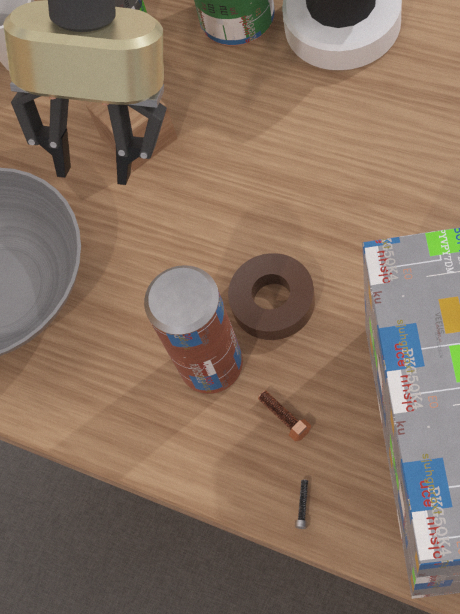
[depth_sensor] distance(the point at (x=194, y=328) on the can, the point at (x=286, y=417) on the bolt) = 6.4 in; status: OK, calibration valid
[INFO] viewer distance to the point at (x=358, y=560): 32.9 in
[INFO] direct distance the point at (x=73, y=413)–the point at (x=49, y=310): 4.4 in
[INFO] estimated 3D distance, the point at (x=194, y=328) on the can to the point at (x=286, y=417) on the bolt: 6.4 in
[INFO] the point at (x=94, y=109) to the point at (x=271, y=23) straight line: 9.6 in
